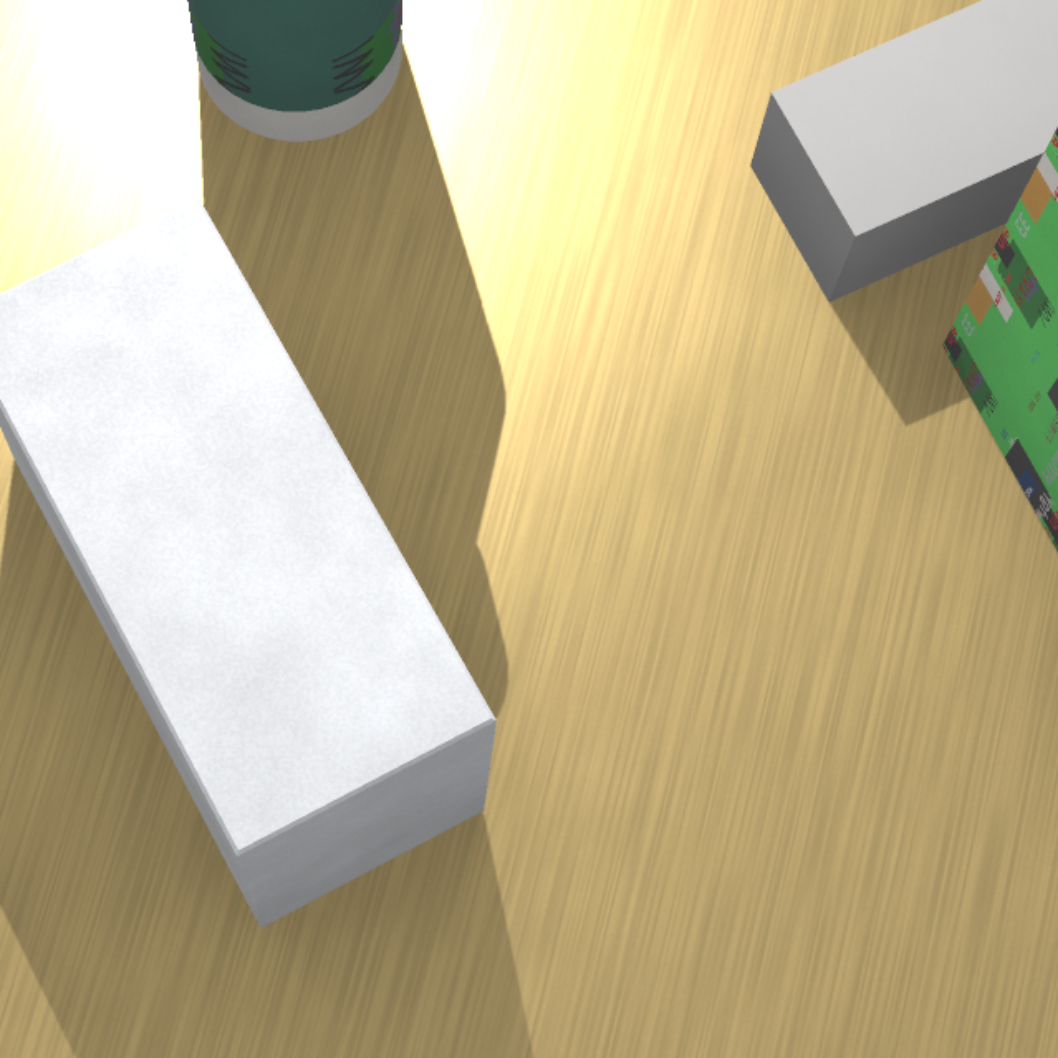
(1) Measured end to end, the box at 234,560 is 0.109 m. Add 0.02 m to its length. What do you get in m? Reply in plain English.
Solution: It works out to 0.129 m.
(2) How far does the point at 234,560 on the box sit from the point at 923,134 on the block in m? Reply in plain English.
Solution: Measured point to point, the point at 923,134 on the block and the point at 234,560 on the box are 0.149 m apart.
